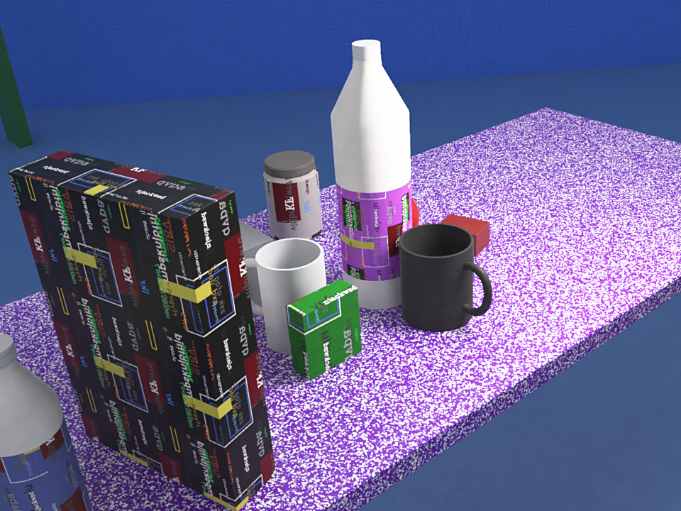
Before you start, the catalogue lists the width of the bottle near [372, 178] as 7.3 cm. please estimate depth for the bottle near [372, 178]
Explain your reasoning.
True size = 7.3 cm (from the question)
Edge pixels: (336, 175), (410, 173)
Apparent size = √((410 − 336)² + (175 − 173)²) = 74 px
Focal length ≈ 770 px
Distance = focal length × true size ÷ apparent size = 770 × 7.3 ÷ 74 = 76.0 cm
